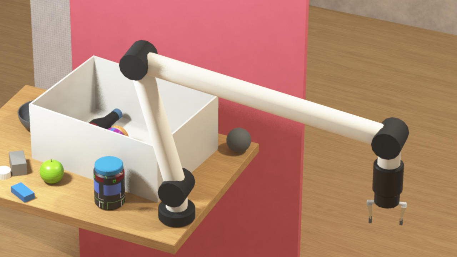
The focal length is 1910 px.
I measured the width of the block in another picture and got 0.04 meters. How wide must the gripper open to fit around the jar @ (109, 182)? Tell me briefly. Maybe 0.08 meters.
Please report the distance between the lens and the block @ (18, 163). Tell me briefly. Roughly 5.02 meters.
